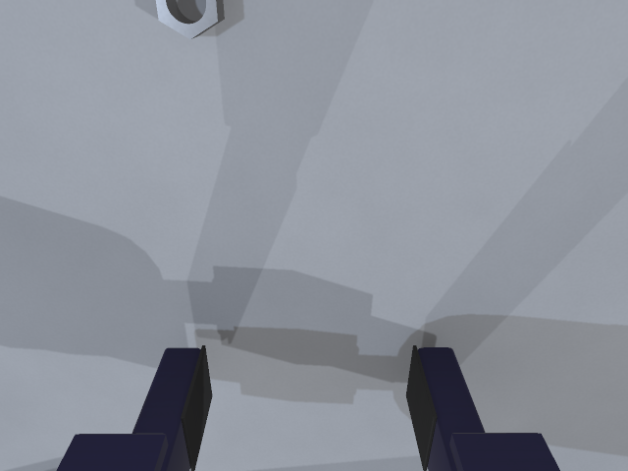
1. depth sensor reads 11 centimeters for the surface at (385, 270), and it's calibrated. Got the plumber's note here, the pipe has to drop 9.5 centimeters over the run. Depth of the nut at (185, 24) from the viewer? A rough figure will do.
8 centimeters
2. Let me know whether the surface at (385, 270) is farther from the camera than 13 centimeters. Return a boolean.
False
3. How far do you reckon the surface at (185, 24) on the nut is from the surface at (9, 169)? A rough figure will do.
5 centimeters
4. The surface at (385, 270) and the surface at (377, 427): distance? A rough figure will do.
6 centimeters
